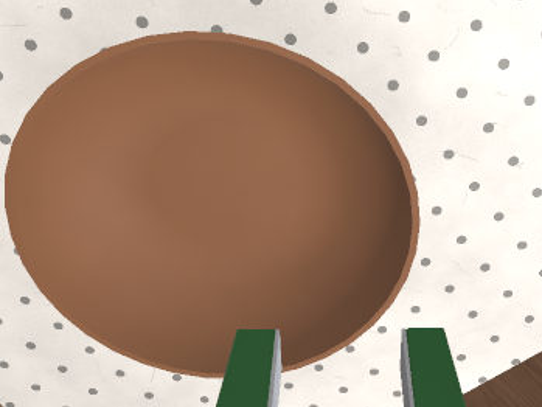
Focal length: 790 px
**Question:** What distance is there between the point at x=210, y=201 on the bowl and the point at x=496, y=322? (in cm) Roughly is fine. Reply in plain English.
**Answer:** Measured point to point, the point at x=210, y=201 on the bowl and the point at x=496, y=322 are 15 centimetres apart.

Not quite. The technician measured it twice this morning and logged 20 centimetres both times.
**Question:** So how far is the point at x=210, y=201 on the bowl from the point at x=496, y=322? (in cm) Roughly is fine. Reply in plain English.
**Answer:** From the point at x=210, y=201 on the bowl to the point at x=496, y=322 it is 20 centimetres.

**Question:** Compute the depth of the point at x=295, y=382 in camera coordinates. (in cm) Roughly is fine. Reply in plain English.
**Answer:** Measured from the camera, the point at x=295, y=382 is 53 centimetres away.

